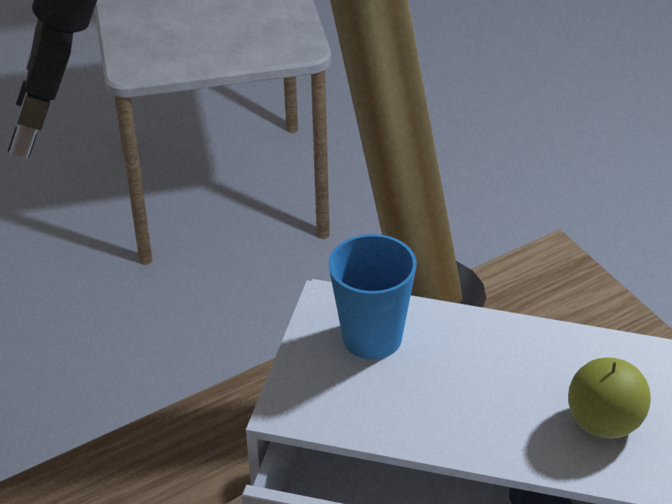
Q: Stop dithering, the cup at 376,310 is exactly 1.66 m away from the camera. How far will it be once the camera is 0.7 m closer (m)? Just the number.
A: 0.96
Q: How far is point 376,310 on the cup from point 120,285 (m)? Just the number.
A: 2.55
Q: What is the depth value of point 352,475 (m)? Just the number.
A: 1.75
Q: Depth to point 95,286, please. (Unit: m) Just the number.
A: 4.13
